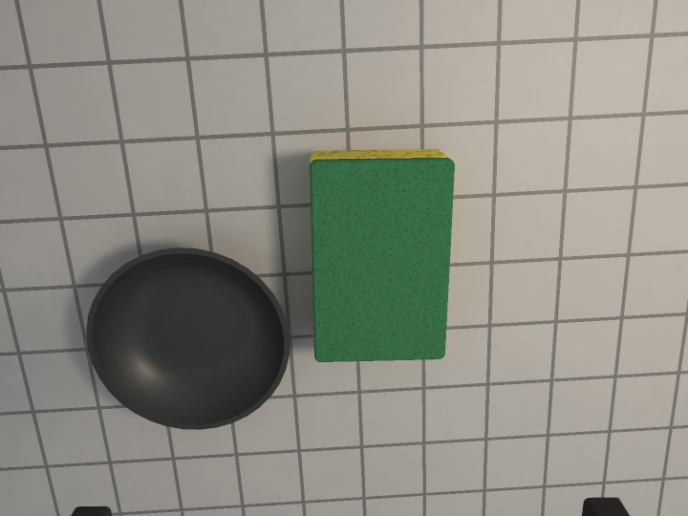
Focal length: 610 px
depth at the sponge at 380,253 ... 29.3 cm
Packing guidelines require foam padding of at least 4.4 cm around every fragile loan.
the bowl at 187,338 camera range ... 33.5 cm
